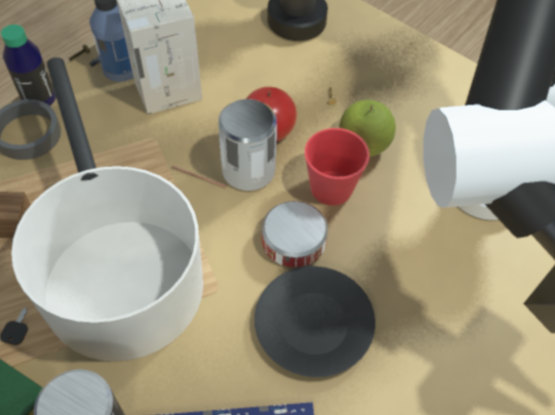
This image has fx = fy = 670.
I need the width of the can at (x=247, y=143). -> 7.1 cm
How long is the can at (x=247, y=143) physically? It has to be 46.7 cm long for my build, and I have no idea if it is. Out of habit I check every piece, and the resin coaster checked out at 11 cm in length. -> 12.2 cm
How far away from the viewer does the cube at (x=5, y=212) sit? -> 83.3 cm
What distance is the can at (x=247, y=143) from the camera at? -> 83.3 cm
